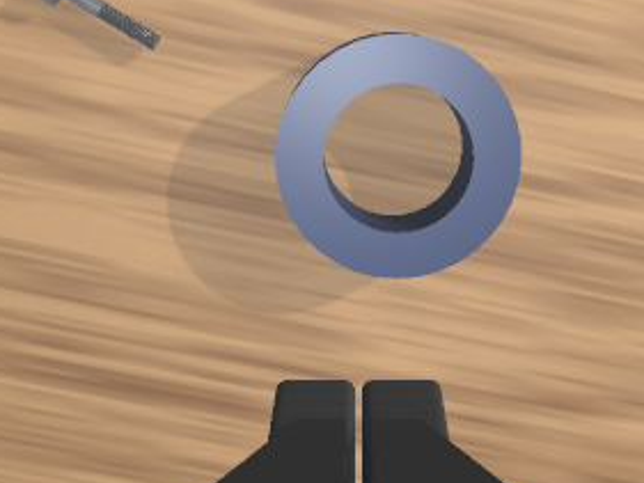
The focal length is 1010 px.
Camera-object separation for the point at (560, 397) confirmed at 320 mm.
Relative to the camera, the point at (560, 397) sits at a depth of 320 mm.
